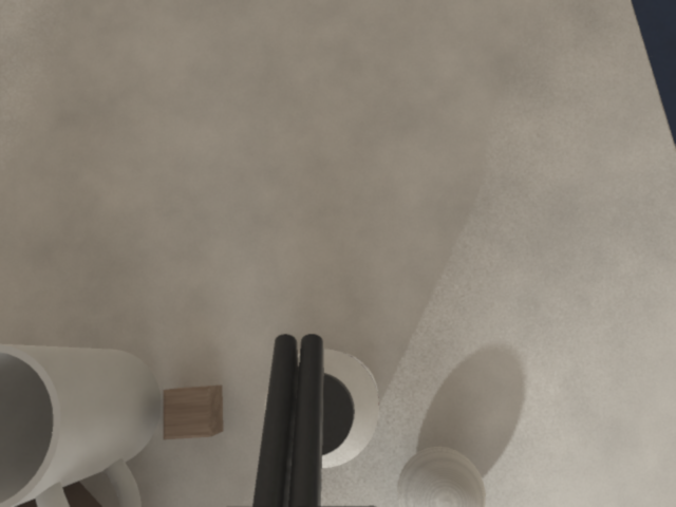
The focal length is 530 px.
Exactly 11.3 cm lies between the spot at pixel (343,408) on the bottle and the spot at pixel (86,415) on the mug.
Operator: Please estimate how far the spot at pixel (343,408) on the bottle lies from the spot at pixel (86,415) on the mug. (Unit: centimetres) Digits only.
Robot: 11.3
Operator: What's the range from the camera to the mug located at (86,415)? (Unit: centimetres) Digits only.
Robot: 22.6
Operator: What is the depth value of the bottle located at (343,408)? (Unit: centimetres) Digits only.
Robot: 19.7
